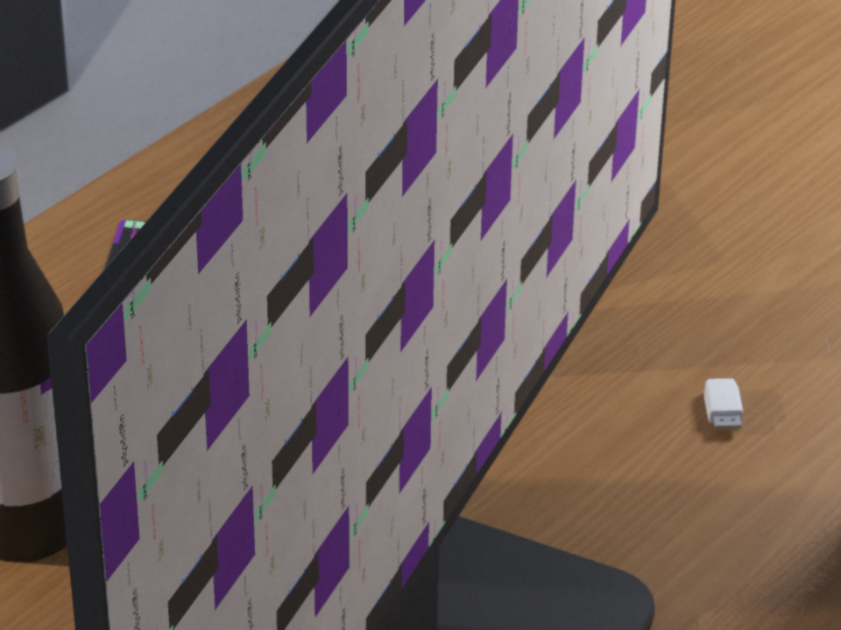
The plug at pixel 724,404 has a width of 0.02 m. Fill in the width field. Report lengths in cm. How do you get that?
Physical size = 2.0 cm (given)
There's nothing to calculate: the width is 2.0 cm.
